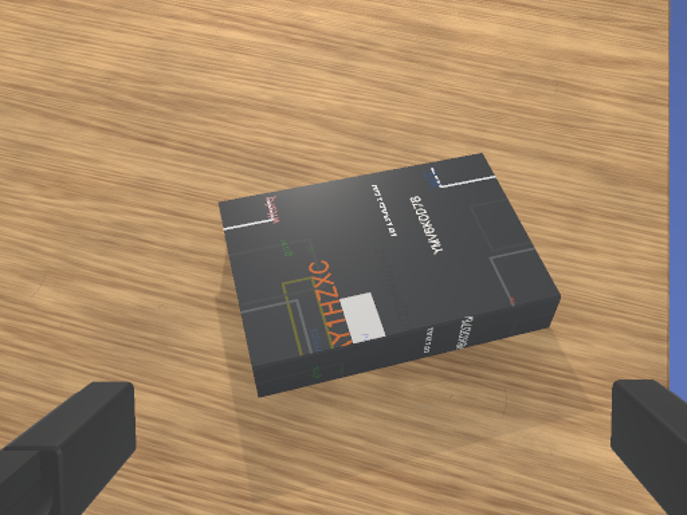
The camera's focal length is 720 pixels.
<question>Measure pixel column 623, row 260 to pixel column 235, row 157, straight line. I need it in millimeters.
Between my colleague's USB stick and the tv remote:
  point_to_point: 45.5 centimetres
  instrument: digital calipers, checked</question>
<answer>about 266 millimeters</answer>
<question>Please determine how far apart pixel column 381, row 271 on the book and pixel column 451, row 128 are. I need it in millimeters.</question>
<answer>about 168 millimeters</answer>
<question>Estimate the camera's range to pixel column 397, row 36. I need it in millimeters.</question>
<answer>about 592 millimeters</answer>
